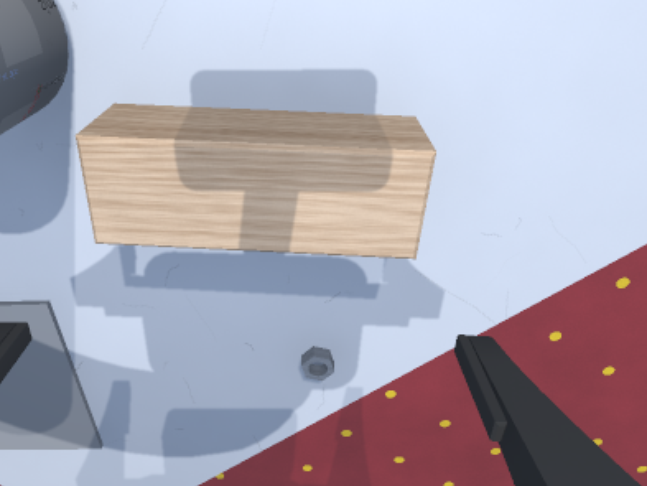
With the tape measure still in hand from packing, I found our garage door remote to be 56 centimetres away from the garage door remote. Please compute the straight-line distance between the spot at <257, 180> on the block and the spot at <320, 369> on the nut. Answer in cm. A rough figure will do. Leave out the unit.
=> 11
